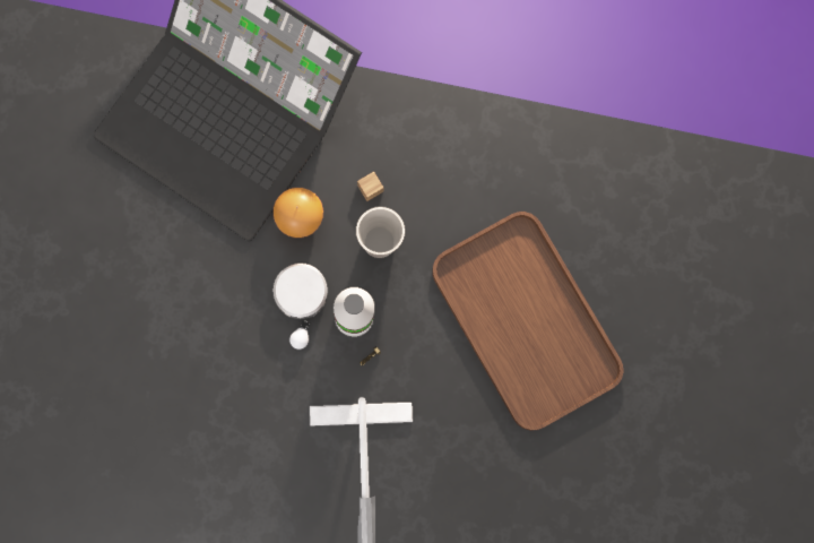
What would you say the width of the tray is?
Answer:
0.19 metres
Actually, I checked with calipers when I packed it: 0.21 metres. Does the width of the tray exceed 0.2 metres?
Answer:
yes
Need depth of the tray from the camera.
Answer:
2.4 metres
